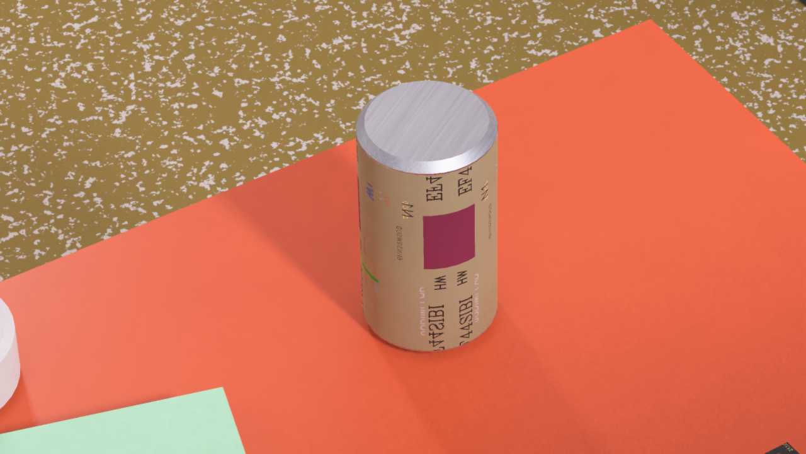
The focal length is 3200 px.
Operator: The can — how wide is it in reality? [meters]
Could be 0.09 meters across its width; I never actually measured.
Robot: roughly 0.06 meters
